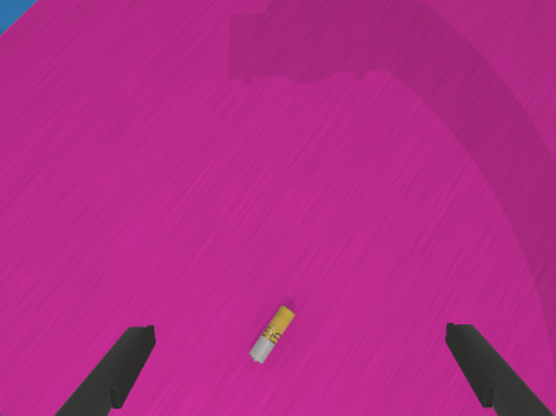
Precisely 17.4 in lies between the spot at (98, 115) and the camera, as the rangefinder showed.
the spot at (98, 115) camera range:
17.4 in
